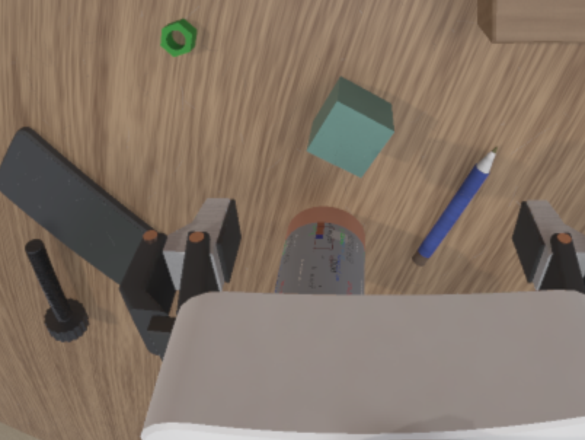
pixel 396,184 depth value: 10.3 inches.
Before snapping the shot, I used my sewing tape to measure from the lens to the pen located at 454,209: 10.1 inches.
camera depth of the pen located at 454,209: 10.1 inches.
